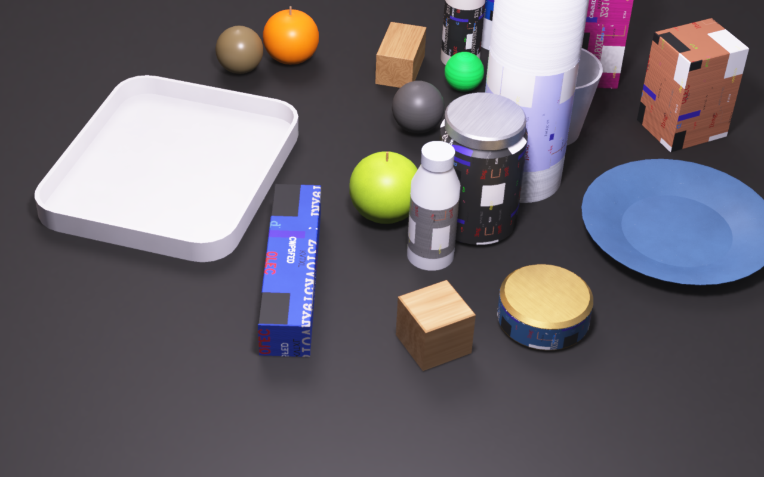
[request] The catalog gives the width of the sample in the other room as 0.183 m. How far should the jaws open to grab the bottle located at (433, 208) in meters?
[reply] 0.044 m
